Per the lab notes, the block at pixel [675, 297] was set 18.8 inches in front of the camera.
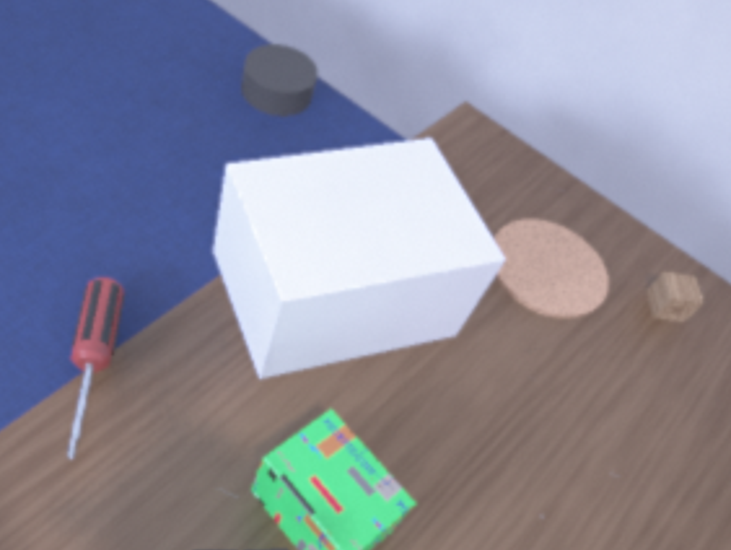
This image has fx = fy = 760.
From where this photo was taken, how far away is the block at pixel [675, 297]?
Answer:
18.8 inches
